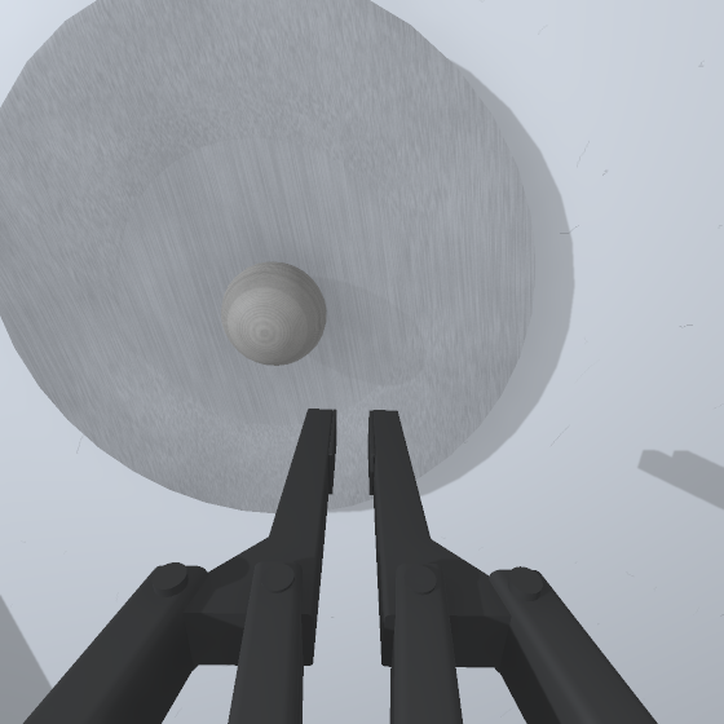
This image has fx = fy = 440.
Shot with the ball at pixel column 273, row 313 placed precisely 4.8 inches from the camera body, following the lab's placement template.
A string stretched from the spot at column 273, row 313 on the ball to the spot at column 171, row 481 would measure 3.9 inches.
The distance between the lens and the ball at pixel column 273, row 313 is 4.8 inches.
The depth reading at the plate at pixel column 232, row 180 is 5.4 inches.
